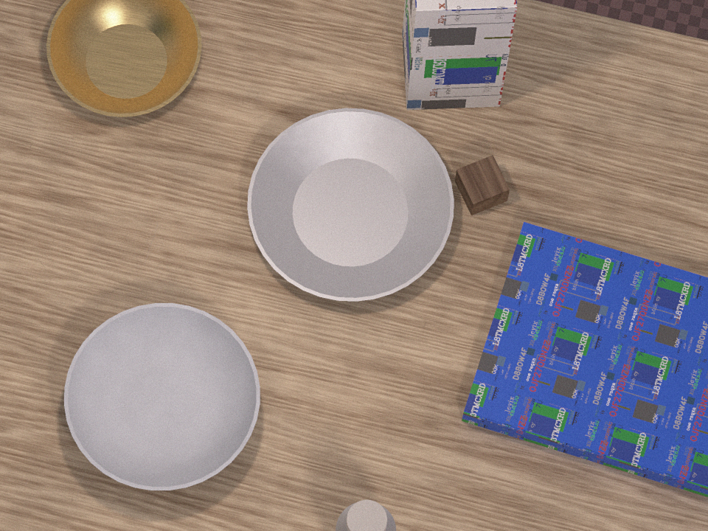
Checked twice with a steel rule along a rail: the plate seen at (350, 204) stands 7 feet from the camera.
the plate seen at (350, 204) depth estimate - 7 feet
